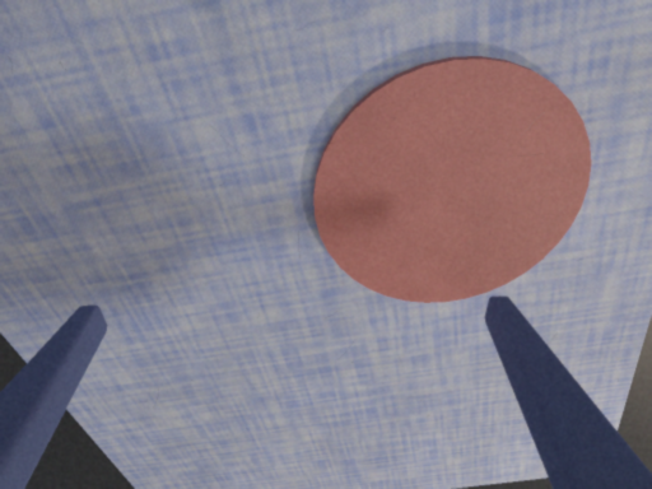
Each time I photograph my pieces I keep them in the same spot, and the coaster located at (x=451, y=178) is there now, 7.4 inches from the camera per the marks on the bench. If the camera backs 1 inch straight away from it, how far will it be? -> 8.4 inches
